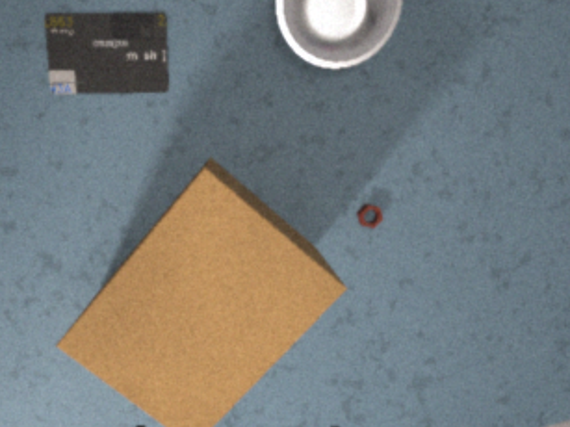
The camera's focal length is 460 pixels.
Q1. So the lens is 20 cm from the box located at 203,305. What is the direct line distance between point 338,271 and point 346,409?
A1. It comes to 9.5 cm.

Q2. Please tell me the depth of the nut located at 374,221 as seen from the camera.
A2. The camera is 27.8 cm from the nut located at 374,221.

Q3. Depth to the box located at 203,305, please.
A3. It's 20 cm away.

